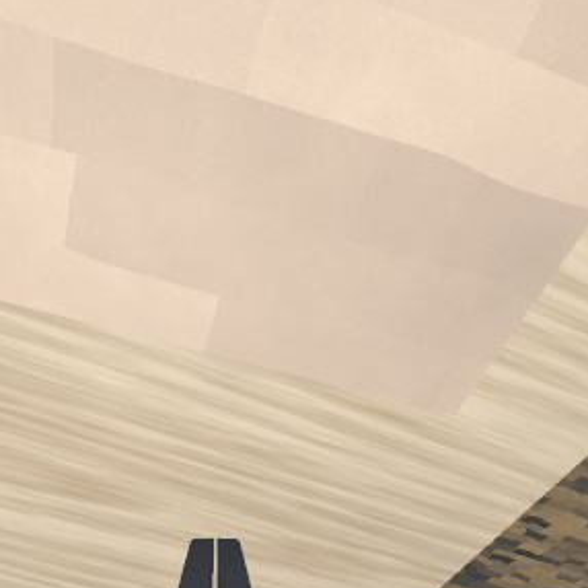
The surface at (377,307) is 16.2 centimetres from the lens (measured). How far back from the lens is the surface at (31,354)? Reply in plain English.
Depth: 15.1 centimetres.
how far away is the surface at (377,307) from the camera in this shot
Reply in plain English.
The answer is 16.2 centimetres.
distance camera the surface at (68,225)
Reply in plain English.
That's 13.6 centimetres.
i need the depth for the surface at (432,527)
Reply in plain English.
Depth: 21.1 centimetres.
